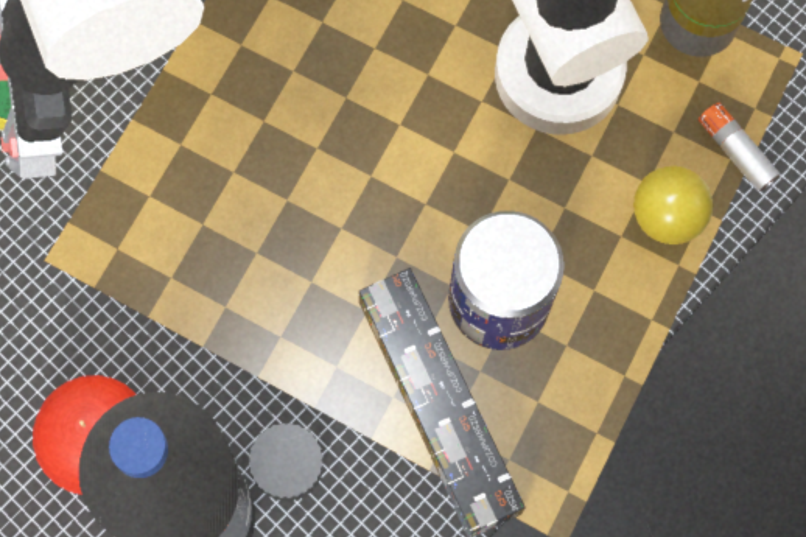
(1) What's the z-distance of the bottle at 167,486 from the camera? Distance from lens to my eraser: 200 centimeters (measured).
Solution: 98 centimeters
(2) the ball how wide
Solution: 5.5 centimeters
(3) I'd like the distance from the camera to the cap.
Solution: 123.2 centimeters
